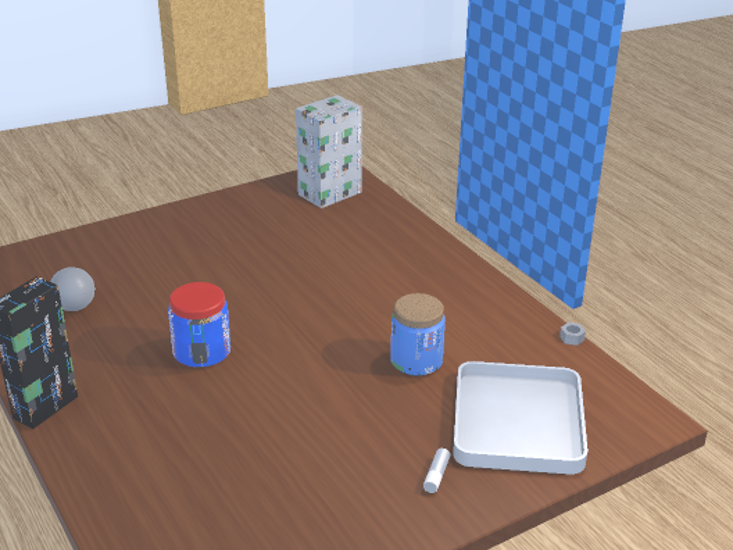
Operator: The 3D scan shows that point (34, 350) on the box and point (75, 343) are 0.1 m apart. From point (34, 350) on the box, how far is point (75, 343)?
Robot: 0.1 m
